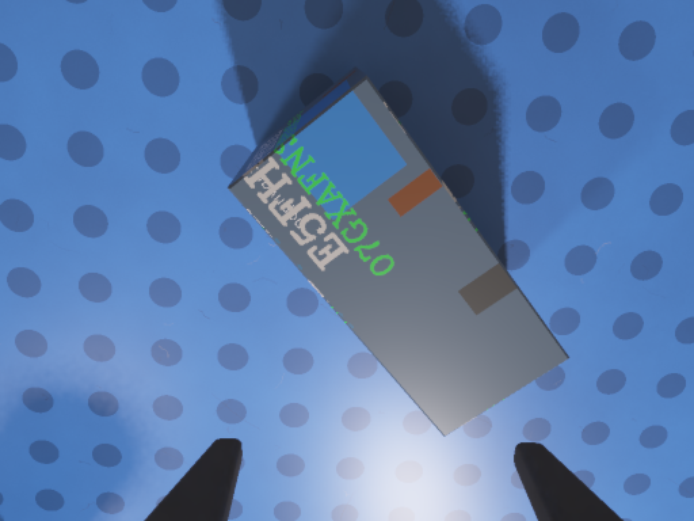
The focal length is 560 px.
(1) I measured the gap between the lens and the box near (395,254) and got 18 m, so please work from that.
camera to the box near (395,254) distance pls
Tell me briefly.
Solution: About 18cm, going by the photo. Is 18 m a typo?
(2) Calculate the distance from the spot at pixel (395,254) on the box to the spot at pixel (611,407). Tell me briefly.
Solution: I'd say 19cm.
